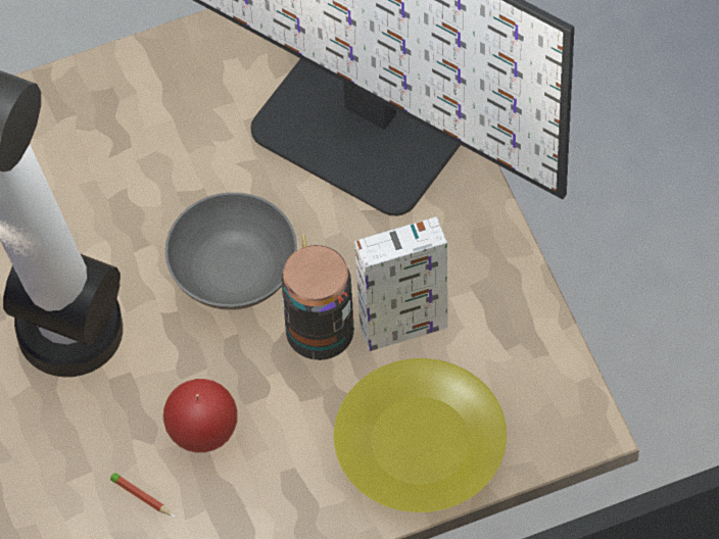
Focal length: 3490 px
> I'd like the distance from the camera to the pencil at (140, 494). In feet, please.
12.4 ft
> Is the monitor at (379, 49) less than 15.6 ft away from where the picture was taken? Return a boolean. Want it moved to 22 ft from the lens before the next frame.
true
